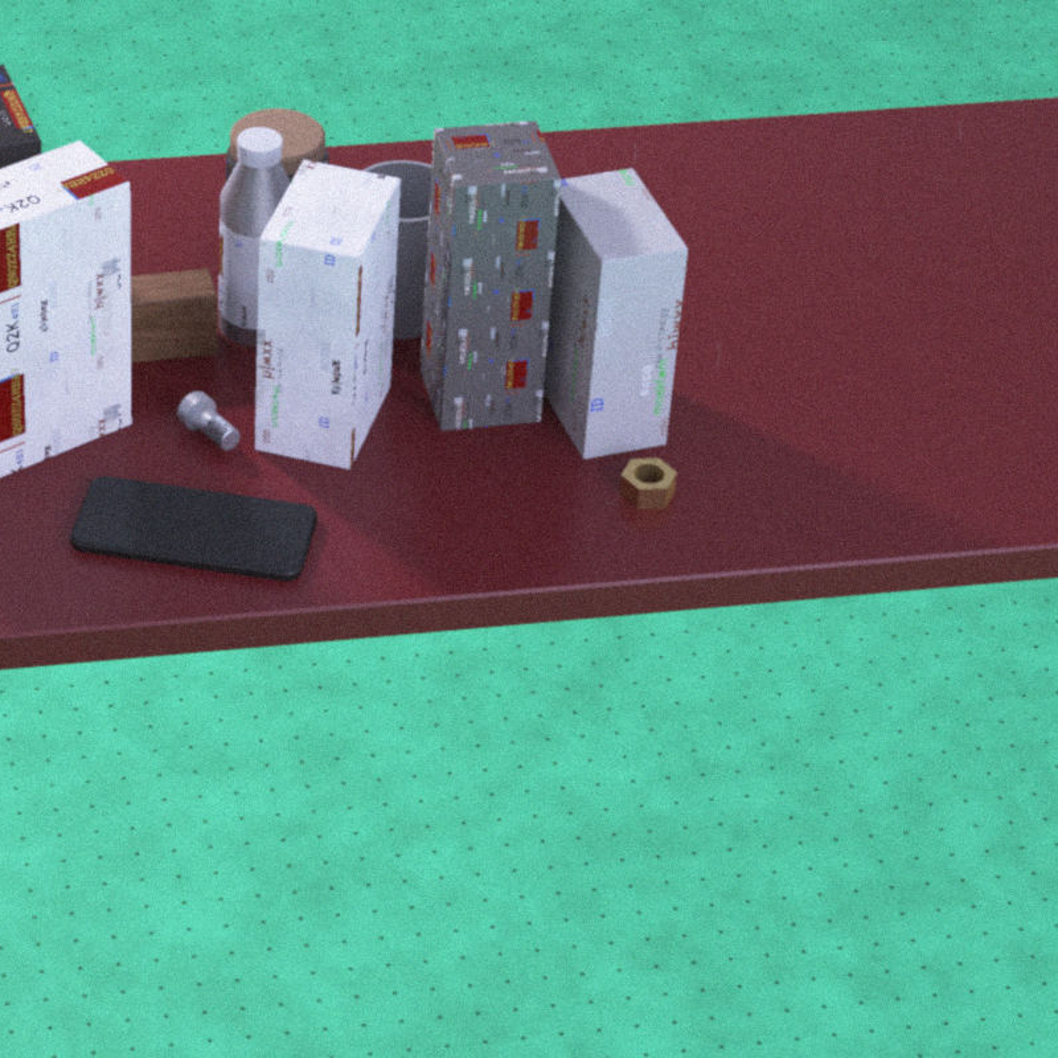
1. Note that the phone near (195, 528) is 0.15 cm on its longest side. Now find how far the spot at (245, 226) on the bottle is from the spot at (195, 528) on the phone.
0.23 m
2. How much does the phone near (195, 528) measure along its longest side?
Roughly 0.15 m. The 0.15 cm figure must have the wrong number or unit.
